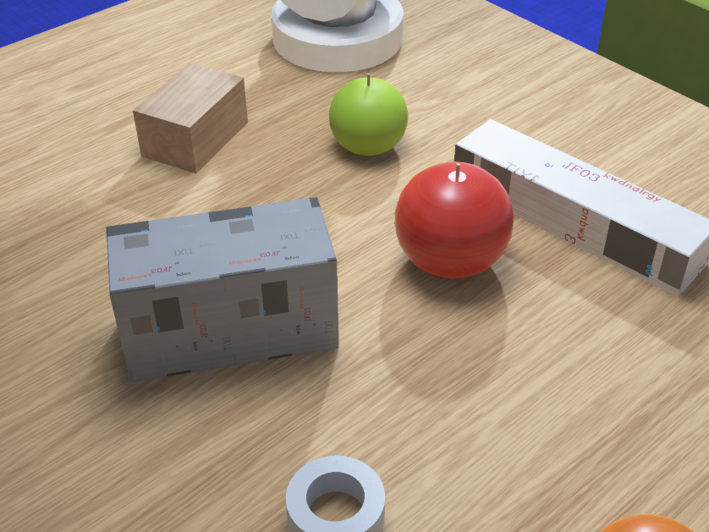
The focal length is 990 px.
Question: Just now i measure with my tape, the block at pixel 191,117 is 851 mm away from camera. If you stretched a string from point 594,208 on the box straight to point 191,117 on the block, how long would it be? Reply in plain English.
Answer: I get 349 mm.

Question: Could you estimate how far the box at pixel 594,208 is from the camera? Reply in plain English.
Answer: It's 766 mm away.

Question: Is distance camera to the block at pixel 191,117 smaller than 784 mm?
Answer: No

